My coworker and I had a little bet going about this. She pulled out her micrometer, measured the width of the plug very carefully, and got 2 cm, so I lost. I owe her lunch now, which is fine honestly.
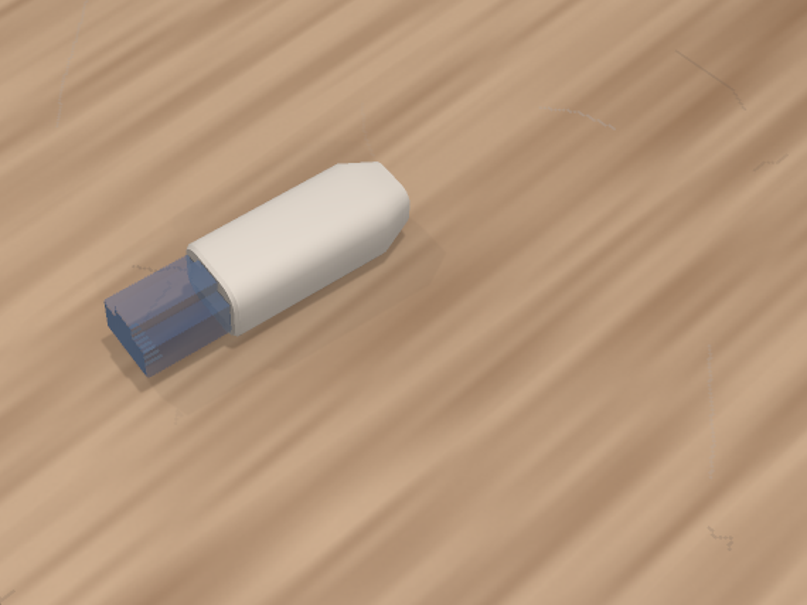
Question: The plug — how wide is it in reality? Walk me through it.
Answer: Actual size = 2.0 cm (given)
Answer: 2.0 cm
